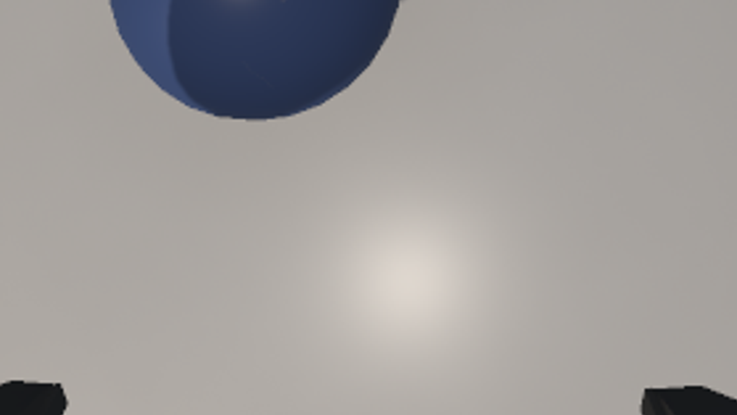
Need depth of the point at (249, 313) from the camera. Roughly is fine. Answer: 17 cm
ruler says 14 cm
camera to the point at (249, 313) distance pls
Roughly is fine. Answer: 14 cm
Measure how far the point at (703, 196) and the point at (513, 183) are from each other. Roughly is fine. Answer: 4 cm
